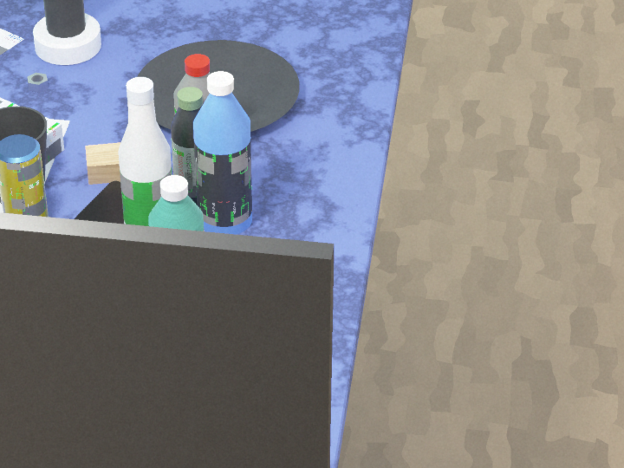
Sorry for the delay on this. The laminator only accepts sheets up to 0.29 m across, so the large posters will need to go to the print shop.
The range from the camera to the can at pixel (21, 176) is 1.97 m.
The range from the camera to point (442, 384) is 2.87 m.
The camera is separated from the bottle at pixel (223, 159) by 1.98 m.
